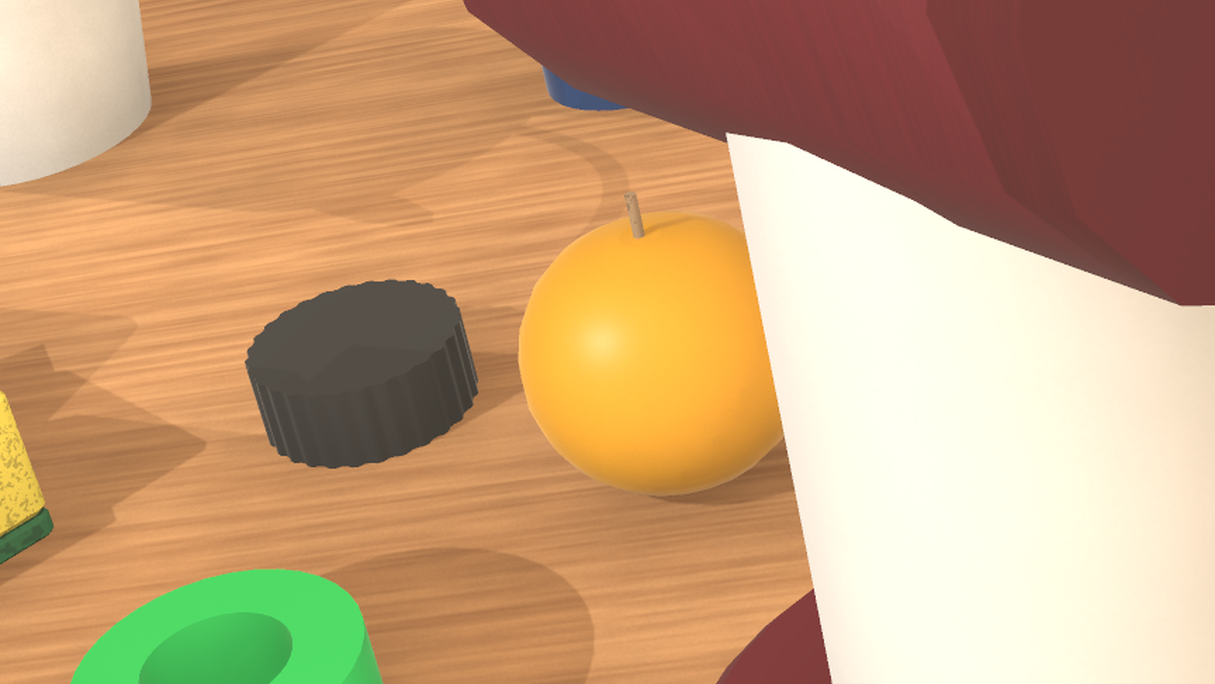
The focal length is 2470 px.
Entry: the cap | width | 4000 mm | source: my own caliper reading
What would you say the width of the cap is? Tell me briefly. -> About 53 mm, going by the photo. Is 4000 mm a typo?
